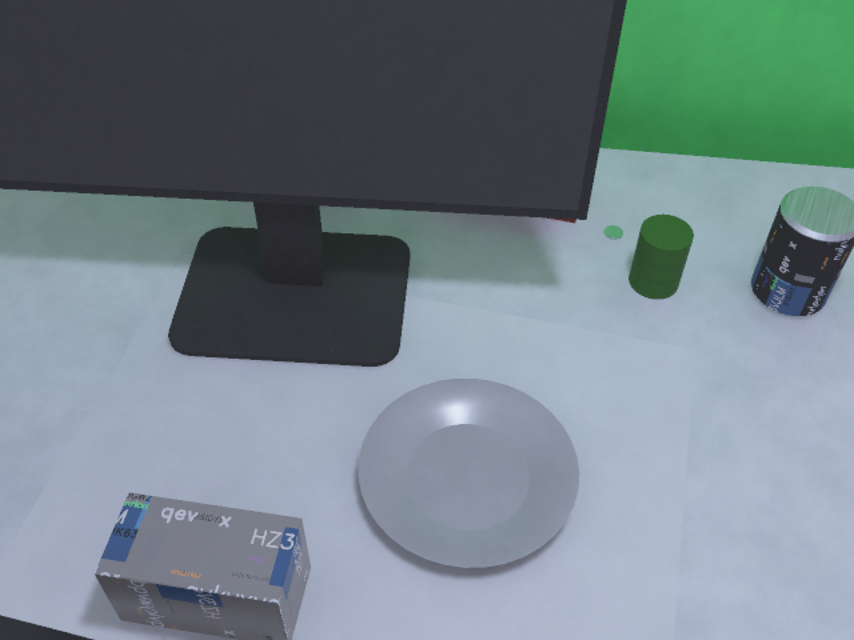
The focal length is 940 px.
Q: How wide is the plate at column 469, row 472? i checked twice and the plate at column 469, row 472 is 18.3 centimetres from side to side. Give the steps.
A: True size = 18.3 cm, as given
There's nothing to calculate: the width is 18.3 cm.
